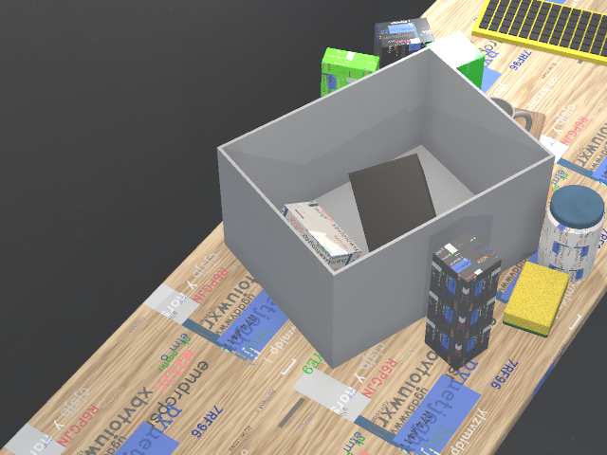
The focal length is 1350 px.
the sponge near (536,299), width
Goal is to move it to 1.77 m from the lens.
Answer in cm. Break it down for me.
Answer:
Distance ≈ 205.2 cm
Endpoints: (513, 290), (558, 307)
Size in pixels = sqrt((558 - 513)^2 + (307 - 290)^2) = 48 px
Physical size = distance * size in pixels / focal length = 205.2 * 48 / 1350 = 7.3 cm
